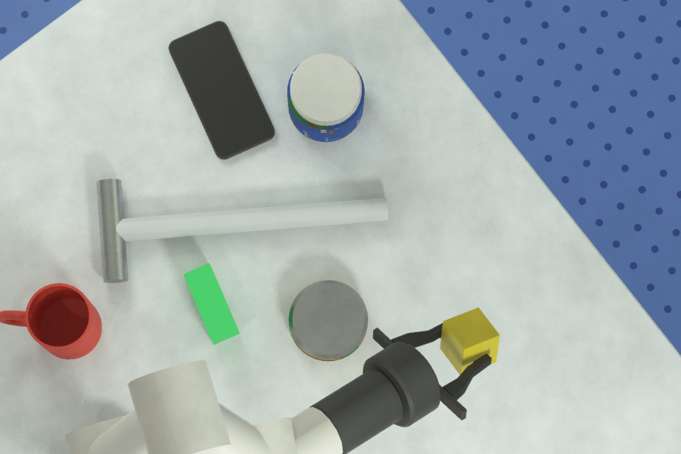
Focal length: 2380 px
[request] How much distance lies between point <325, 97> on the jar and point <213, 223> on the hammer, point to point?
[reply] About 0.6 feet apart.
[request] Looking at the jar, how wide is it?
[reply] Maybe 0.3 feet.
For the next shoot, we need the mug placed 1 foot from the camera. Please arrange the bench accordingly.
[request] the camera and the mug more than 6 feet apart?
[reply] yes
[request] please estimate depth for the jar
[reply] Close to 8.3 feet.
